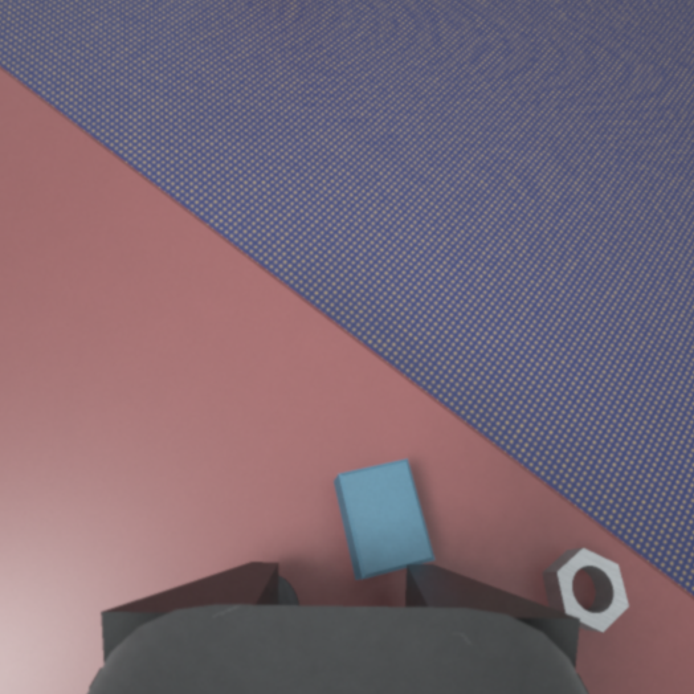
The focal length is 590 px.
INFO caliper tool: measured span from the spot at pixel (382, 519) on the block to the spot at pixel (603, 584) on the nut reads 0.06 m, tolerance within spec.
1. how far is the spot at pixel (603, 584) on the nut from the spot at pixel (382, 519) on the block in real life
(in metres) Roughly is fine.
0.06 m.
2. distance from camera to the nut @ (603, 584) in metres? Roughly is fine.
0.15 m.
